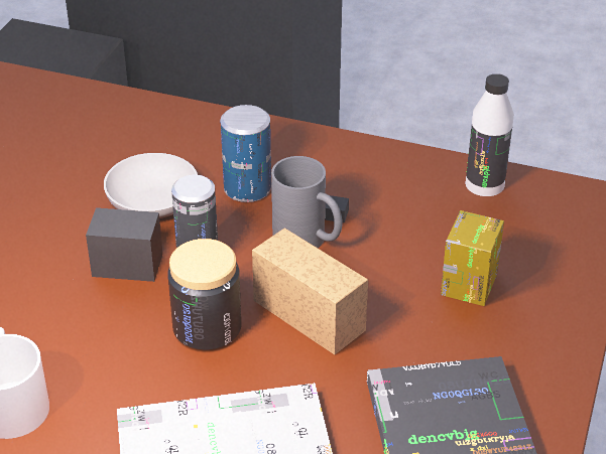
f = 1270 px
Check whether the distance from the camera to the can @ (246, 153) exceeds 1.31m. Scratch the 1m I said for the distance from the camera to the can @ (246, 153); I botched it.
Yes

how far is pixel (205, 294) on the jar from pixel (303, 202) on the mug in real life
Approx. 0.21m

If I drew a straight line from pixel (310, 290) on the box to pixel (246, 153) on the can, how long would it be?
Approx. 0.27m

